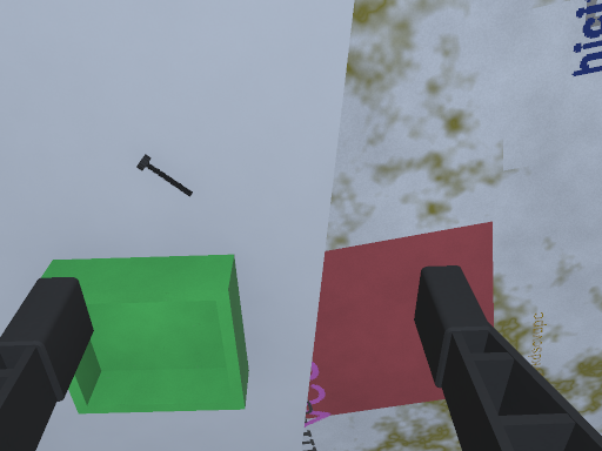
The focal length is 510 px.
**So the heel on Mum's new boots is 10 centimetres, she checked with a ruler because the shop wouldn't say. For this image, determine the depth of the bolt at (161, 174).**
22.9 centimetres

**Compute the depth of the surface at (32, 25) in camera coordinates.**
19.9 centimetres

